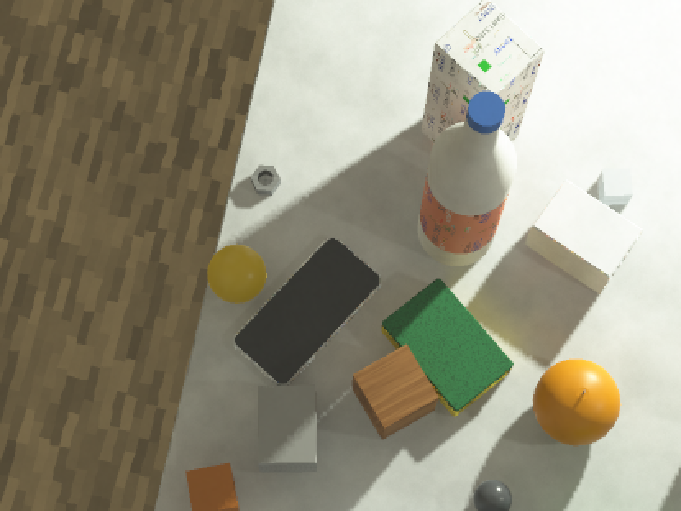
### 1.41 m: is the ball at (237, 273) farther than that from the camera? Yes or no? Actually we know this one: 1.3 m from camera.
no

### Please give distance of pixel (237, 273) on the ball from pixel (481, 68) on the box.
0.27 m

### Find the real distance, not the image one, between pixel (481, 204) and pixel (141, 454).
0.81 m

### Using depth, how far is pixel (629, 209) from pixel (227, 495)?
0.44 m

